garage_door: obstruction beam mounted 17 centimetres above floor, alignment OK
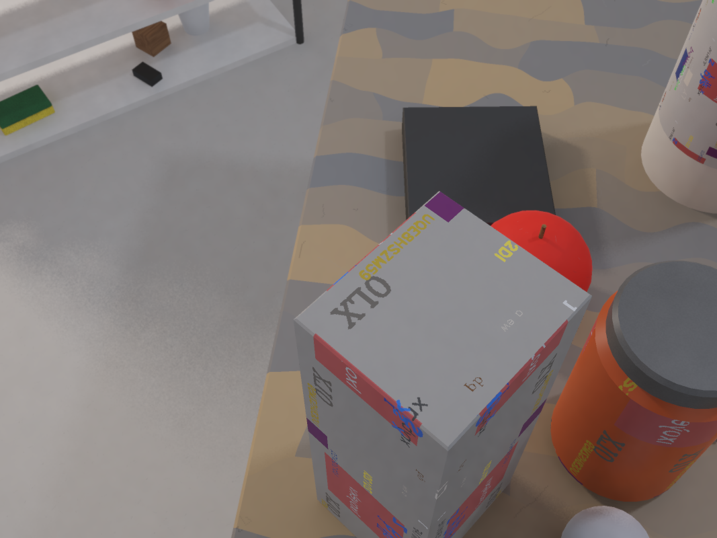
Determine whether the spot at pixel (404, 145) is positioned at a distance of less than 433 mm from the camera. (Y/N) N
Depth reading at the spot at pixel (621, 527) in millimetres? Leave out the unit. 386
